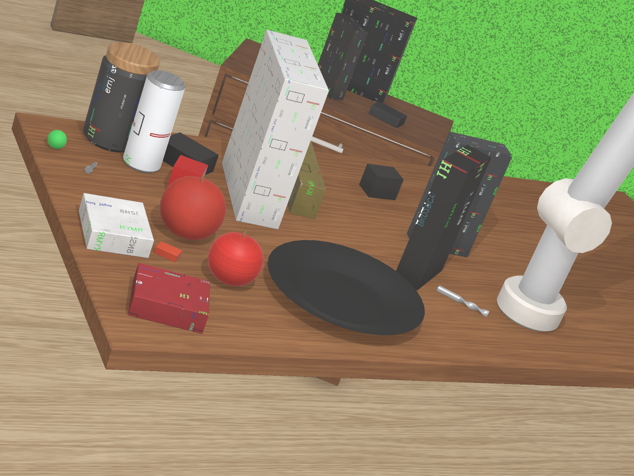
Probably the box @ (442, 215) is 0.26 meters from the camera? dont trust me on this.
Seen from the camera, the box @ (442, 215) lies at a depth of 1.71 meters.
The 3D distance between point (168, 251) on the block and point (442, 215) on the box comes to 0.36 meters.
